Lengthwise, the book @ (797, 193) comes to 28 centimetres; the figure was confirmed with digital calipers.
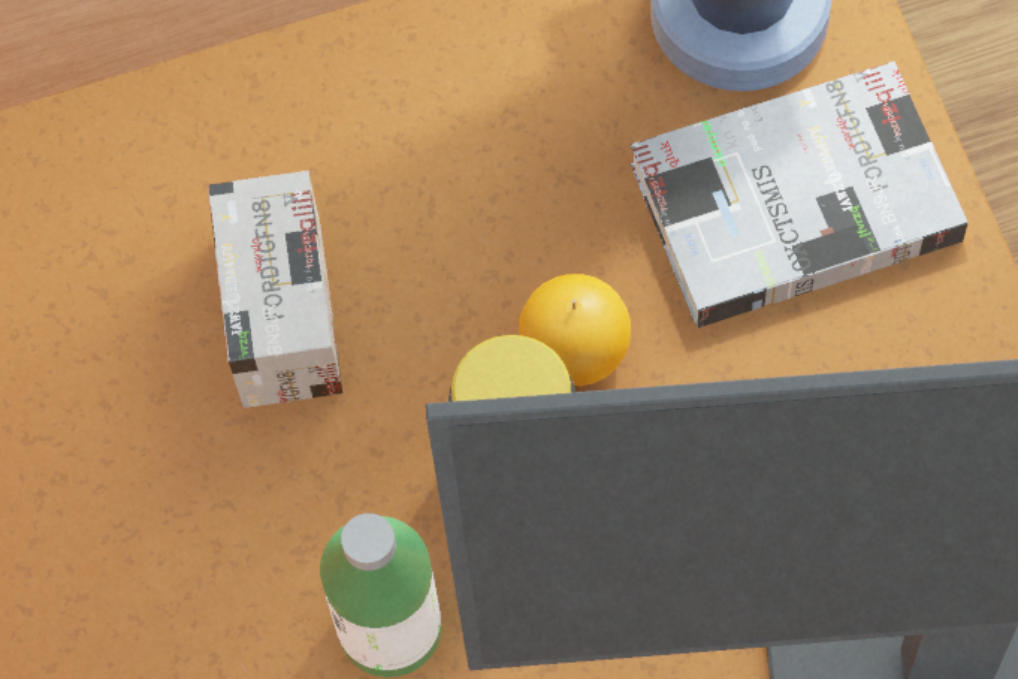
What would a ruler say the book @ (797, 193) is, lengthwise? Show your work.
Real size ≈ 28.0 cm (your figure)
So the length is 28.0 cm.
